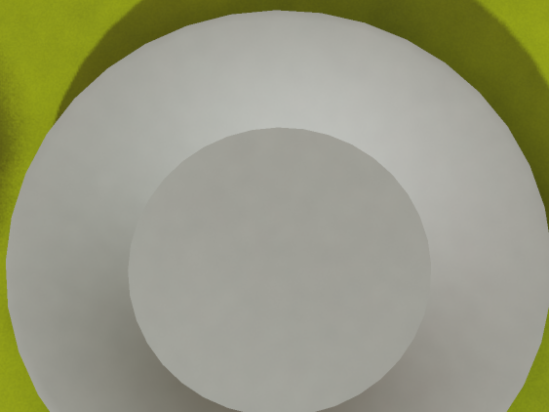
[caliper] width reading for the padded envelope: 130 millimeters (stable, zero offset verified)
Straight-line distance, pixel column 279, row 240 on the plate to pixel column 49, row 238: 74 millimeters.
